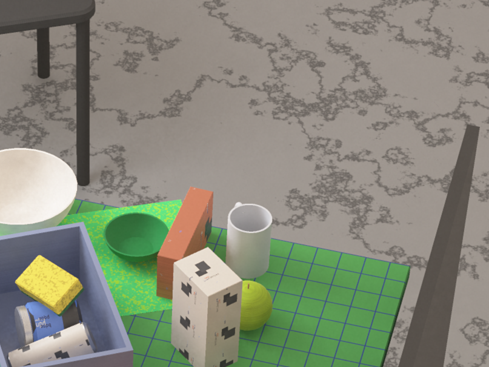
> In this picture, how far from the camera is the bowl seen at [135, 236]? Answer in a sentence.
Measured from the camera, the bowl seen at [135, 236] is 12.3 ft away.
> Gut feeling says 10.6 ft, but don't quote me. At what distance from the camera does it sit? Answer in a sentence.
The bowl seen at [135, 236] is at a depth of 12.3 ft.
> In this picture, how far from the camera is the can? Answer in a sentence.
The distance between the lens and the can is 11.3 ft.
